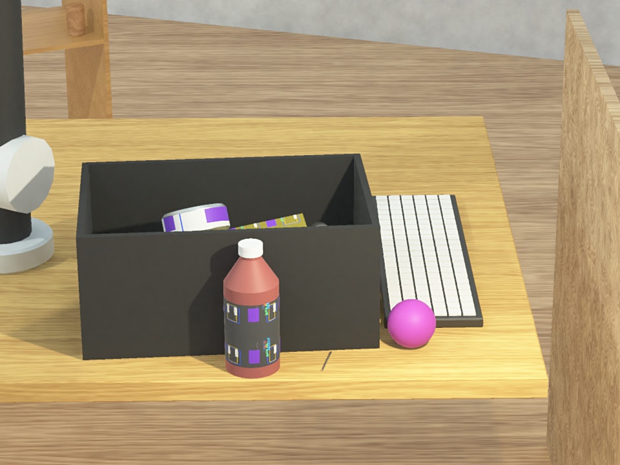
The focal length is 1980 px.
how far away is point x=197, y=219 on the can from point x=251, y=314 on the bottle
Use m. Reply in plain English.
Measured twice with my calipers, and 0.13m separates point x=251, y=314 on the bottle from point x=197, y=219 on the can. I'll go with the given 0.13m.
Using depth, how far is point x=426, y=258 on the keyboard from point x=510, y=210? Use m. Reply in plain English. It comes to 1.5m.
